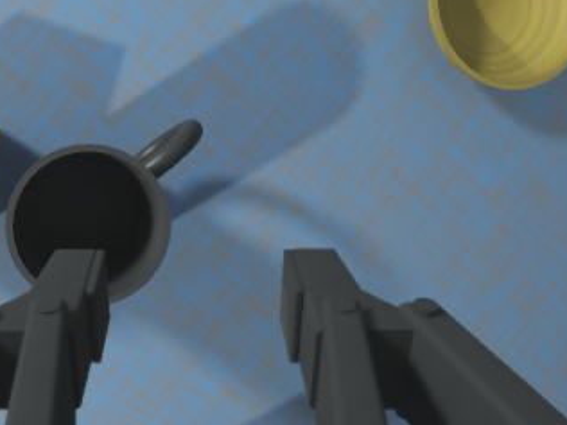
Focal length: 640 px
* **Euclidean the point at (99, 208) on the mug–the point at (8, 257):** 6 centimeters
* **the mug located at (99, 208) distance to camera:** 34 centimeters
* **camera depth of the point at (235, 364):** 38 centimeters
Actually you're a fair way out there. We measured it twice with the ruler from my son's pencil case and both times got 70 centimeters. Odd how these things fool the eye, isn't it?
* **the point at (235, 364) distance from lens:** 70 centimeters
